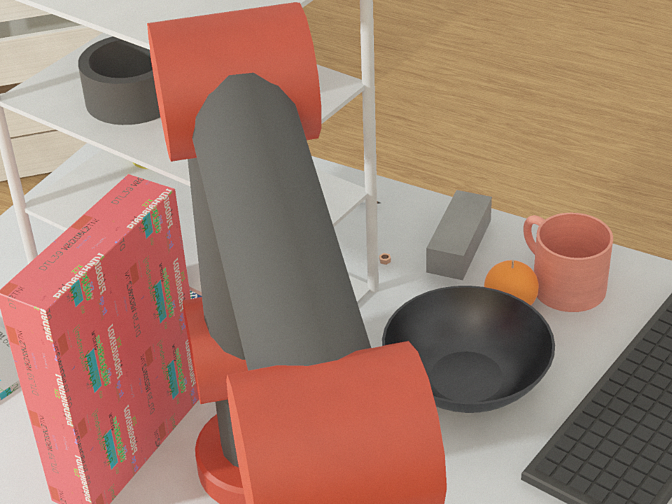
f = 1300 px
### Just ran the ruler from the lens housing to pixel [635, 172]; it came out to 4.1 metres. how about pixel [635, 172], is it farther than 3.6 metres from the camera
yes

